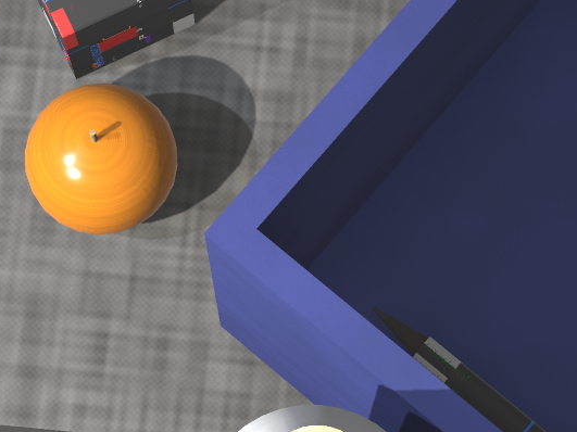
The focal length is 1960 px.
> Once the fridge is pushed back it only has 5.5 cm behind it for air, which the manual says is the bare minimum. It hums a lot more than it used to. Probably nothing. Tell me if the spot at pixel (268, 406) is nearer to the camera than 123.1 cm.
yes
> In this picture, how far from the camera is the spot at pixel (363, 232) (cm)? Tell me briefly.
That's 85.1 cm.
